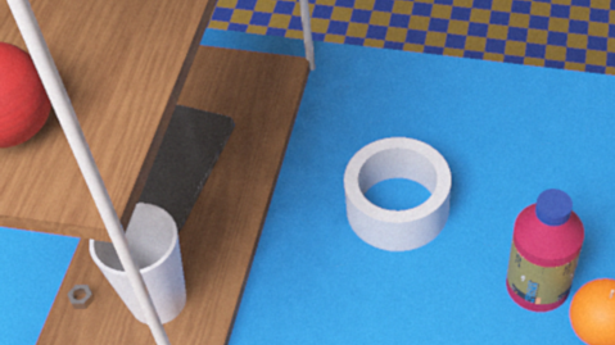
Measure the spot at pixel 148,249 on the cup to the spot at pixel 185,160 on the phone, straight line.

135 mm

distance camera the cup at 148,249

893 mm

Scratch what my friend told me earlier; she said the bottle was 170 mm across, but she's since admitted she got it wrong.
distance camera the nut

902 mm

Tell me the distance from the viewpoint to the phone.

998 mm

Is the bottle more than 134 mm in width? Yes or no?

no

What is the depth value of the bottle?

850 mm

